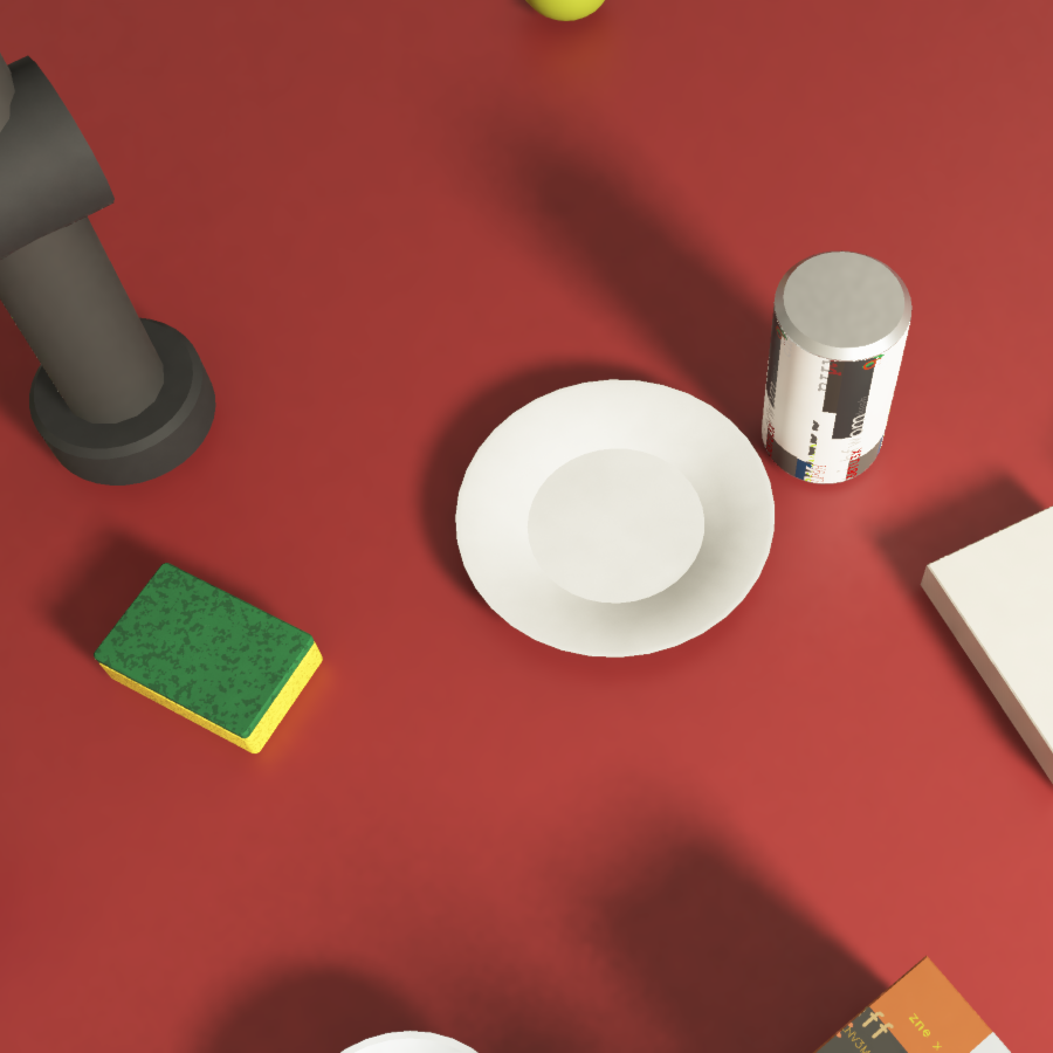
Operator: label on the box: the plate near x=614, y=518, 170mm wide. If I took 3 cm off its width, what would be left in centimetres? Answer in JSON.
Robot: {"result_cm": 14}
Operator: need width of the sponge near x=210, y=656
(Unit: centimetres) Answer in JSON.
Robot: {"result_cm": 6.4}
